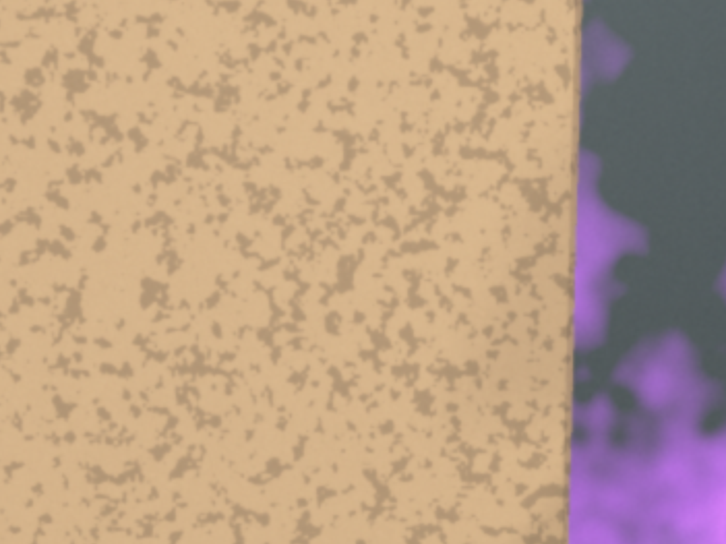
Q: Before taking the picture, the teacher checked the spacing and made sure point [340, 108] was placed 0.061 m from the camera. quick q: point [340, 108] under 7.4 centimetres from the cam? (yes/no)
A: yes
